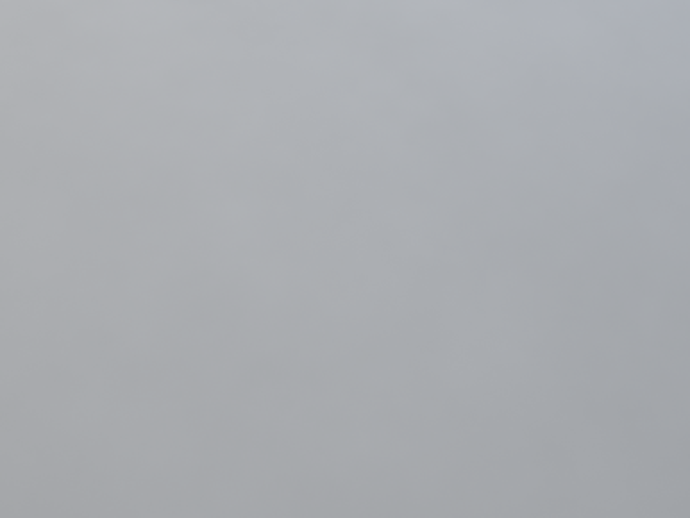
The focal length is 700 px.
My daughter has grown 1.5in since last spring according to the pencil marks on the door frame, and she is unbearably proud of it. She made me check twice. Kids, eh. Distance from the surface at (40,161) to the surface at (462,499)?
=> about 8.7in
